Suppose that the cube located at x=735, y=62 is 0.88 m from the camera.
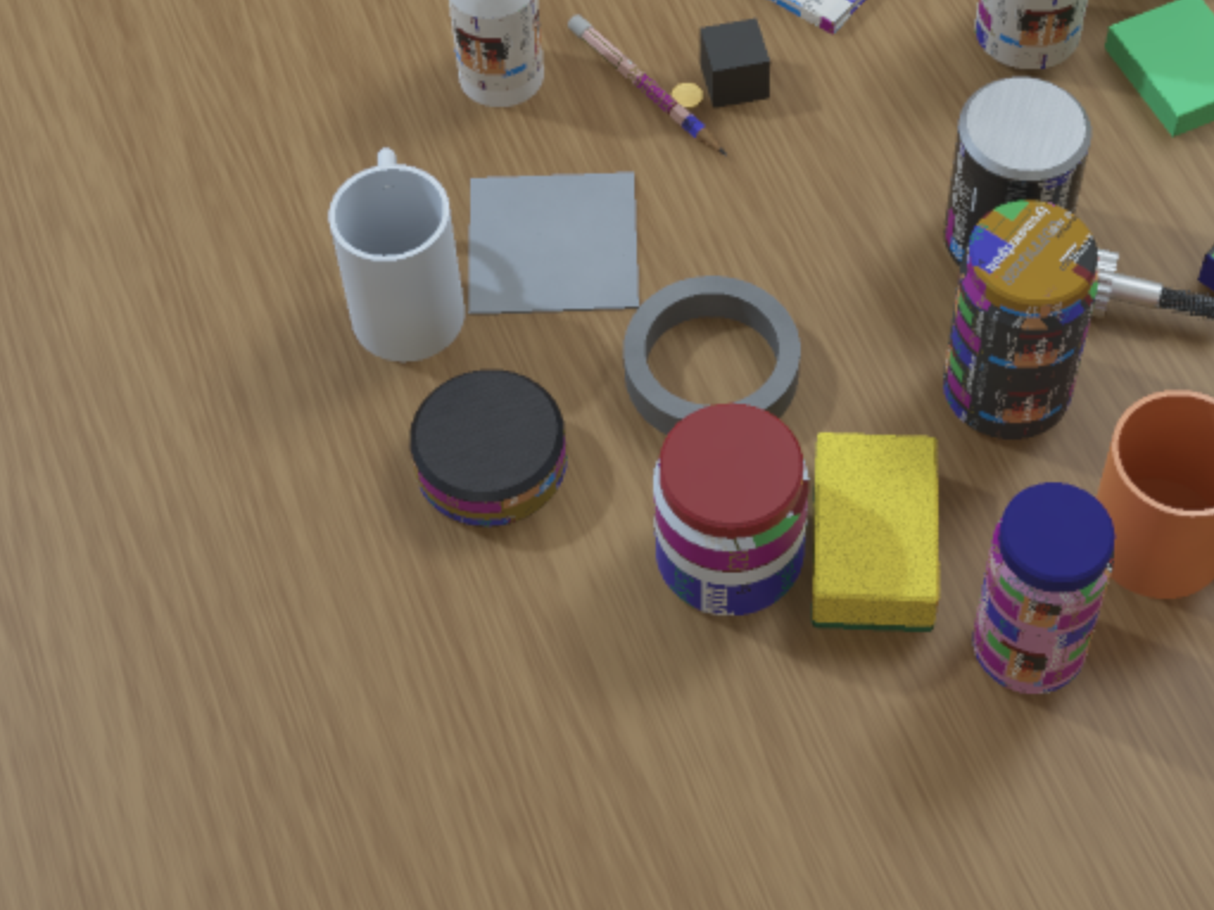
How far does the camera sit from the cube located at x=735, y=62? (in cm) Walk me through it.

Depth = 88.0 cm (from the question)
There's nothing to calculate: the depth is 88.0 cm.
